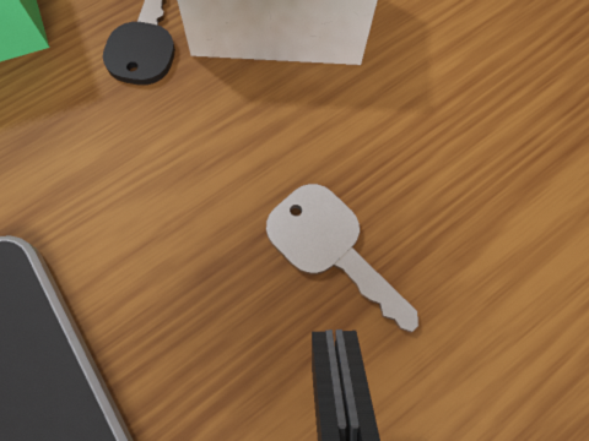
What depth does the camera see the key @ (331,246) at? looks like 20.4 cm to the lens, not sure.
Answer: 15.7 cm
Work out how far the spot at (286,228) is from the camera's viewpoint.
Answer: 15.9 cm
